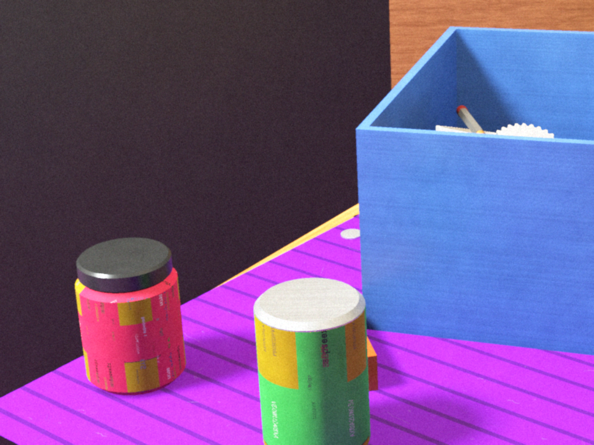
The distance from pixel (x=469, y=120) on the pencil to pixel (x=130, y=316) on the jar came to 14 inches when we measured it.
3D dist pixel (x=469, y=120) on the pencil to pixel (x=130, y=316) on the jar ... 14 inches.
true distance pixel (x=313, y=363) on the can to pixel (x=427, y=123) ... 15 inches.
